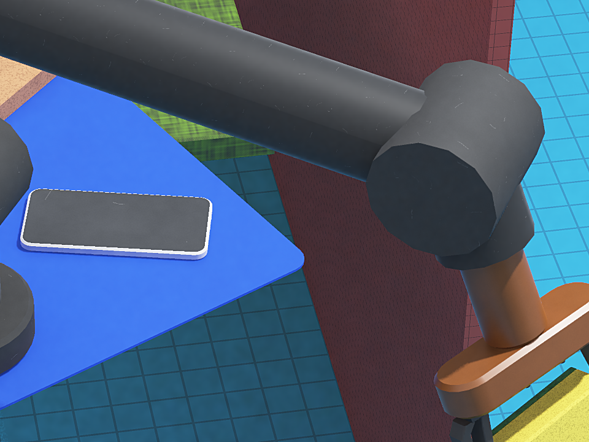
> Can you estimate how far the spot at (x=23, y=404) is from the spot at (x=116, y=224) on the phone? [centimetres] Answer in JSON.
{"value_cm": 100}
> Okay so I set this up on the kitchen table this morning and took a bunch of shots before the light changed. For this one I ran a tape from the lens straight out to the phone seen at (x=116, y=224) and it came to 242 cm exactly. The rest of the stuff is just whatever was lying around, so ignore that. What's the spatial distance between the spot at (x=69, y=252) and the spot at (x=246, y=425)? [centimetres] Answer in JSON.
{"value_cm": 100}
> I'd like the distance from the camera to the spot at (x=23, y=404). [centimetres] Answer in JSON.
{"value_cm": 338}
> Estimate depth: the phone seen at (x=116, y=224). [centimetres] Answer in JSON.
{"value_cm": 242}
